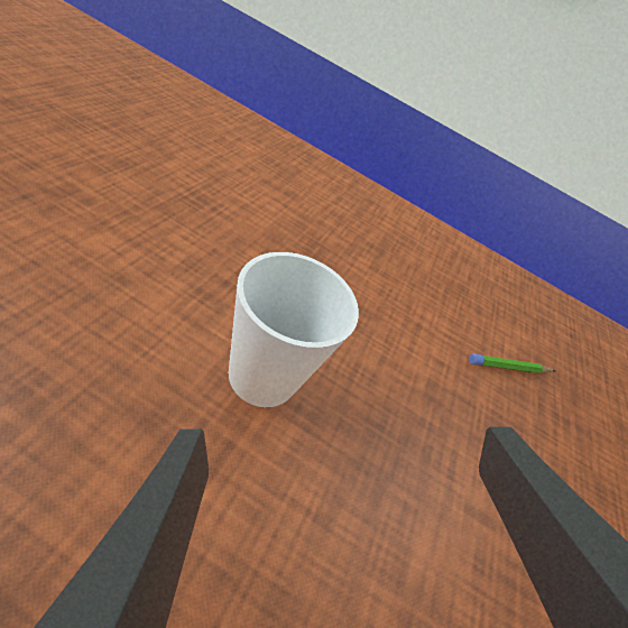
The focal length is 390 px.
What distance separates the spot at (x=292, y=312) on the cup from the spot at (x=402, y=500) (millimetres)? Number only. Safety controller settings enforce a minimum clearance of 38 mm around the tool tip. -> 141
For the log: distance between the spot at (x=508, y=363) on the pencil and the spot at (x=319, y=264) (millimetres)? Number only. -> 230
